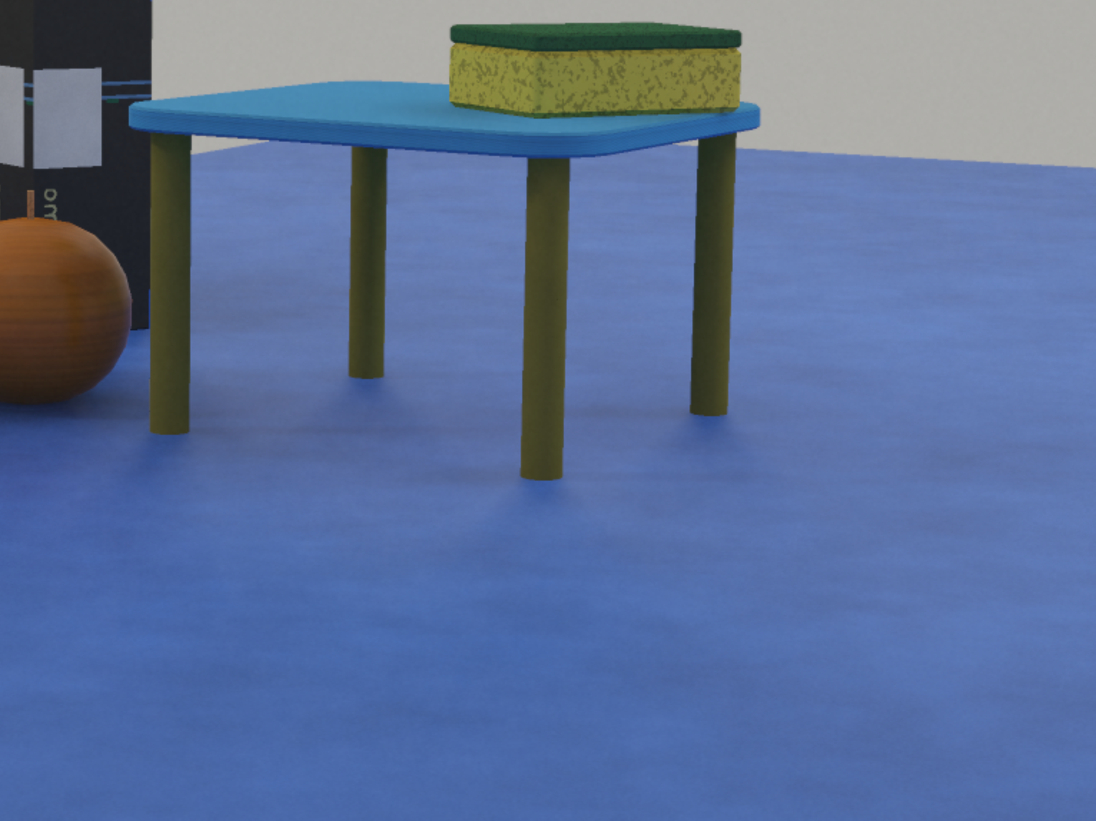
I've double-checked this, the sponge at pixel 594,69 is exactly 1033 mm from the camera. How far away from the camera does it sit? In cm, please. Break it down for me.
Distance = 103.3 cm, as given
No estimate is needed, so the answer is 103.3 cm.
